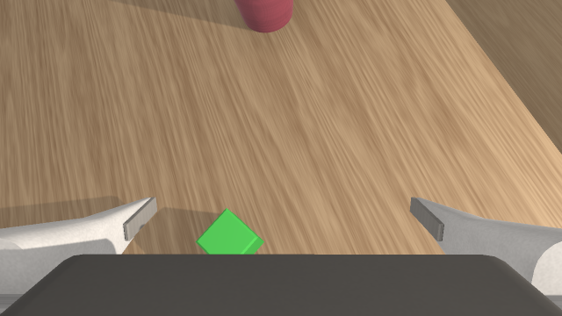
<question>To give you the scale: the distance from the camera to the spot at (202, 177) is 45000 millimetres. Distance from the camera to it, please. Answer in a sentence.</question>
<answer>45000 millimetres can't be right. It looks like about 256 millimetres.</answer>
